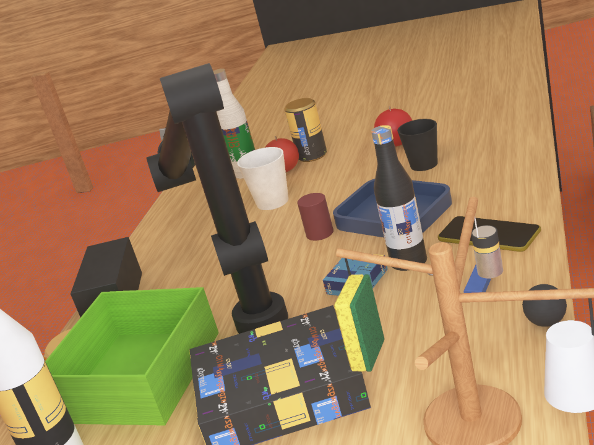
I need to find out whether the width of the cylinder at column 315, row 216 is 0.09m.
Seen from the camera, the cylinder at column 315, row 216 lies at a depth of 1.49m.
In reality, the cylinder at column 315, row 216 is 0.05m wide.
